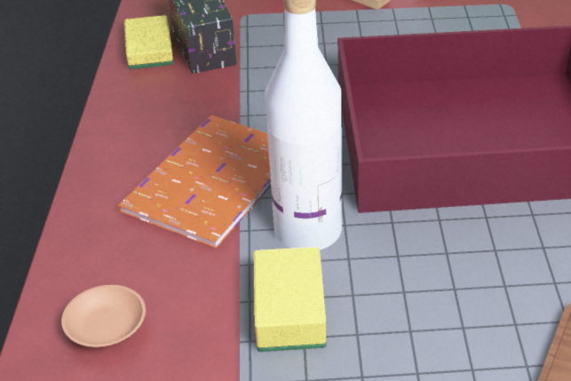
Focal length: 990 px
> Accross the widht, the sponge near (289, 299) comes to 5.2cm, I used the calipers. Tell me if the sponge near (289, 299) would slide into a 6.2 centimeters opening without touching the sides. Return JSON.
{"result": true}
